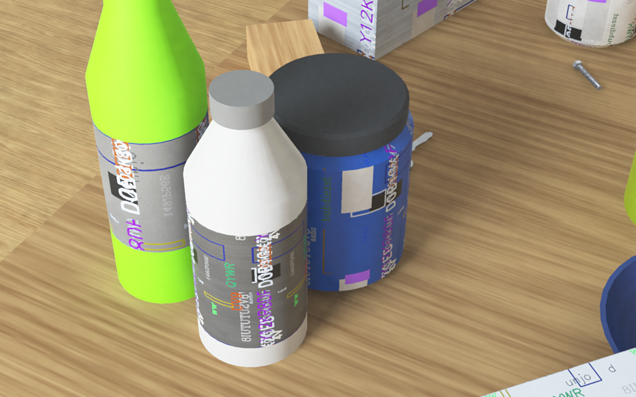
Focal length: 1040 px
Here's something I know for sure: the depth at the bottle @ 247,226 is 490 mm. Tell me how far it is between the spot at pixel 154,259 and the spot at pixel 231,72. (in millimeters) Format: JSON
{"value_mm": 133}

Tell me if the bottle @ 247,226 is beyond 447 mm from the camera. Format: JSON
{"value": true}

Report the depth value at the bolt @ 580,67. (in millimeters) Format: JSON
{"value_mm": 768}

